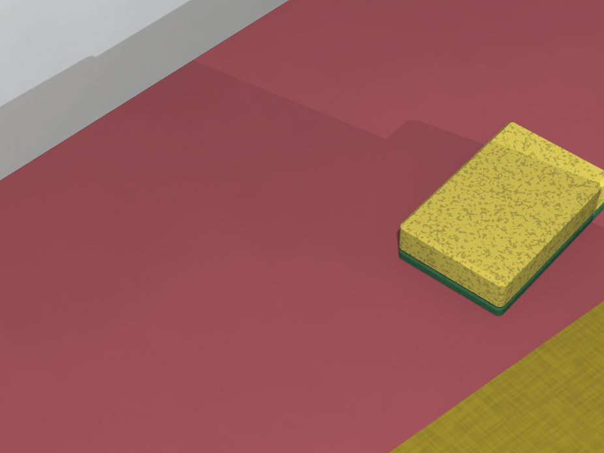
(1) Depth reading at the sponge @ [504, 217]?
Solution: approx. 0.823 meters
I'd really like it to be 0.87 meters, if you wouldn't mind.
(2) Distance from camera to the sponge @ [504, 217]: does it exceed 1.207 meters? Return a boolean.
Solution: false
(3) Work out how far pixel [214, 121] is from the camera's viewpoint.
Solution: approx. 0.91 meters
